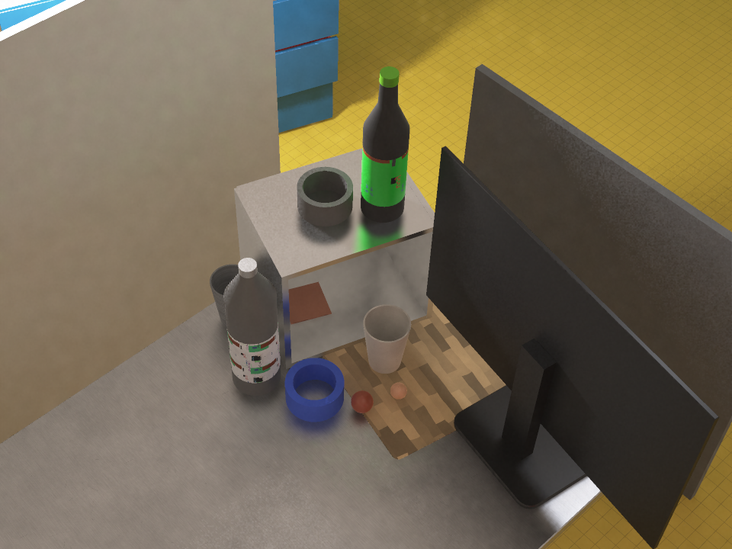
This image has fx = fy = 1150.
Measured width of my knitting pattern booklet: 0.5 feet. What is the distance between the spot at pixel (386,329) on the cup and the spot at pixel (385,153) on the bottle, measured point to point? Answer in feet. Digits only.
1.3

